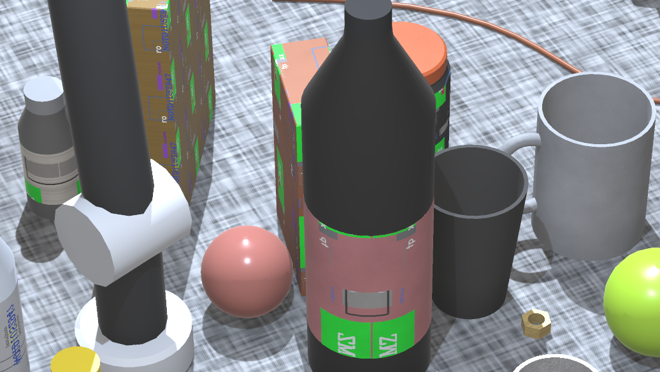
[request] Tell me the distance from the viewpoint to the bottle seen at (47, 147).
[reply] Along the camera's viewing axis, the bottle seen at (47, 147) is 175 centimeters out.
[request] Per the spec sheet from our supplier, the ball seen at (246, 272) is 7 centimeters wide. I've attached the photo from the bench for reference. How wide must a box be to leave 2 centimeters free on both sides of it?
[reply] It works out to 11 centimeters.
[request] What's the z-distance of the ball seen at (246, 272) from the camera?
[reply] The distance between the lens and the ball seen at (246, 272) is 179 centimeters.
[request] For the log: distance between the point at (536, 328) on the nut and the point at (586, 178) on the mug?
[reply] Measured point to point, the point at (536, 328) on the nut and the point at (586, 178) on the mug are 12 centimeters apart.
